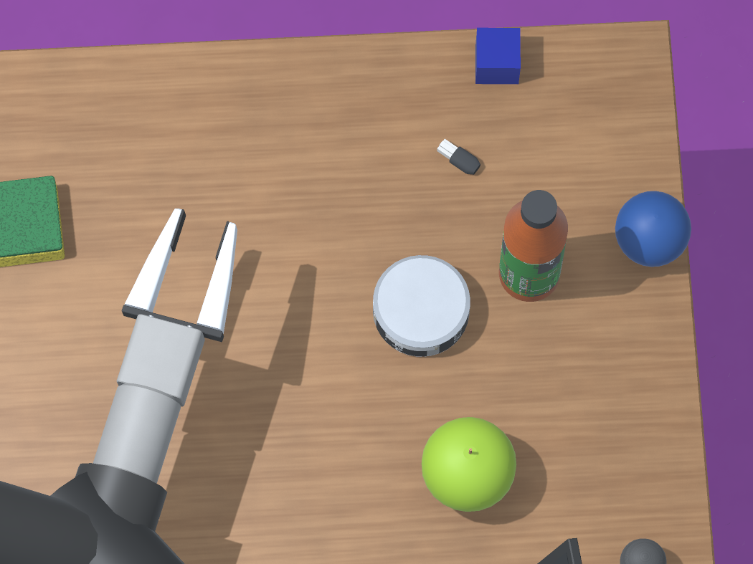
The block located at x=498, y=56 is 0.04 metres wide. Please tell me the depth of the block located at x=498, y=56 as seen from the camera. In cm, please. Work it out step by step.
Physical size ~ 4.0 cm (given)
Edge pixels: (475, 56), (520, 56)
Apparent size = 520 - 475 = 45 px
Focal length ~ 3390 px
Depth = focal length * physical size / apparent size = 3390 * 4.0 / 45 = 301.3 cm
